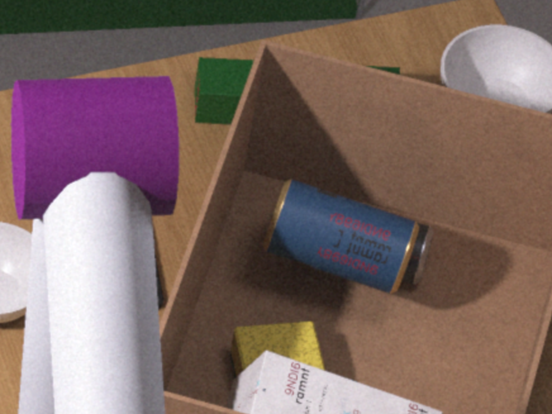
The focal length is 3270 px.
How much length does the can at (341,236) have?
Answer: 0.12 metres.
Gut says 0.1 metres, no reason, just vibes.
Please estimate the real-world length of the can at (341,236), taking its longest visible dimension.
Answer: 0.12 metres.
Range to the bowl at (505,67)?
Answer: 3.04 metres.
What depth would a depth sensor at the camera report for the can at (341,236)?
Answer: 2.79 metres.
